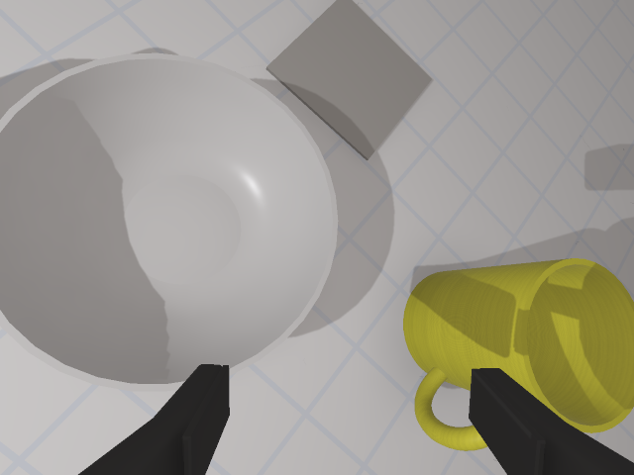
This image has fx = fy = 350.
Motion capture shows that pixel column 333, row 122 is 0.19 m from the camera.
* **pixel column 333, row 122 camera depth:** 0.19 m
